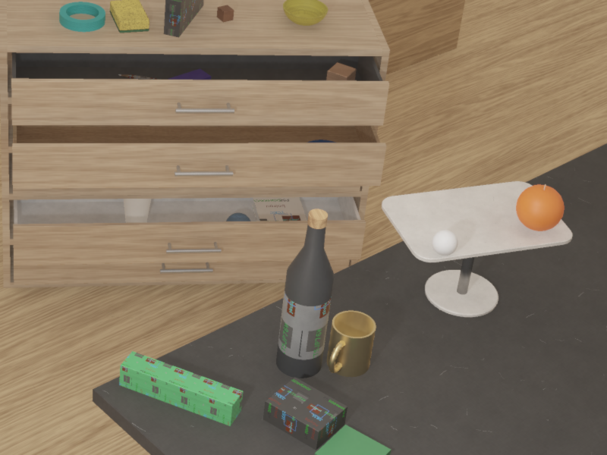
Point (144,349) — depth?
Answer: It's about 11.7 ft away.
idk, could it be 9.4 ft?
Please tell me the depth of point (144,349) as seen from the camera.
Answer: Maybe 11.7 ft.
